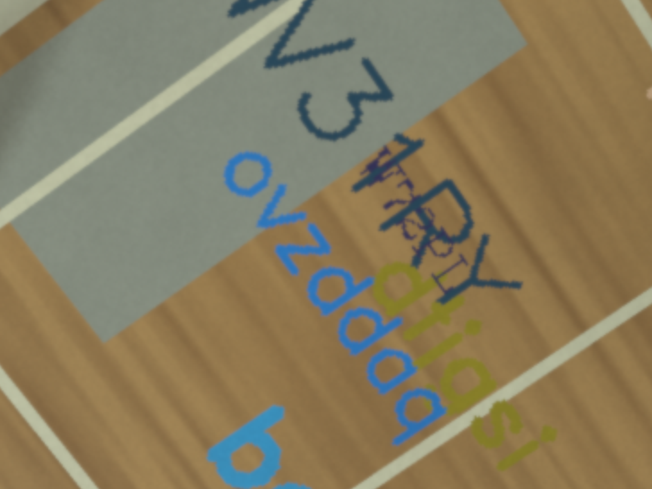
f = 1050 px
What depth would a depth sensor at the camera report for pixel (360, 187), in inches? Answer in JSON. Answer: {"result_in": 4.9}
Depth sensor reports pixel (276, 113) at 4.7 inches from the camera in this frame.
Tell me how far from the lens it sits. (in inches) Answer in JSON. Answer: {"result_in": 4.7}
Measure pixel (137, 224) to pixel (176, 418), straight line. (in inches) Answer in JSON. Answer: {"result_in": 0.9}
